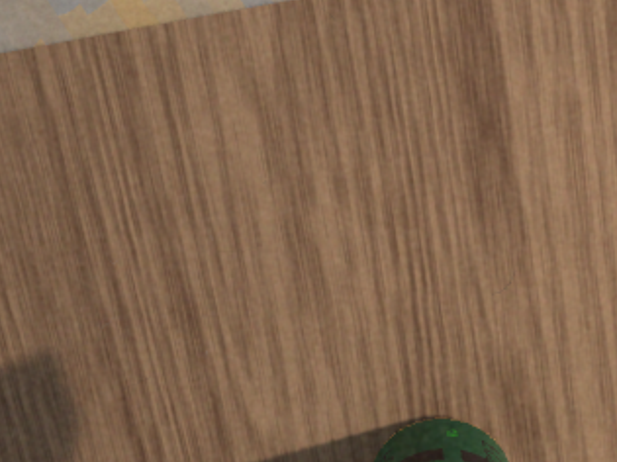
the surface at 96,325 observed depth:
33 centimetres.
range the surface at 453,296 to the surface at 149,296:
11 centimetres.
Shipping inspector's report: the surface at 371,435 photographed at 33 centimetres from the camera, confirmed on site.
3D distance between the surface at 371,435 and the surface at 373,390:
2 centimetres.
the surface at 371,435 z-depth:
33 centimetres.
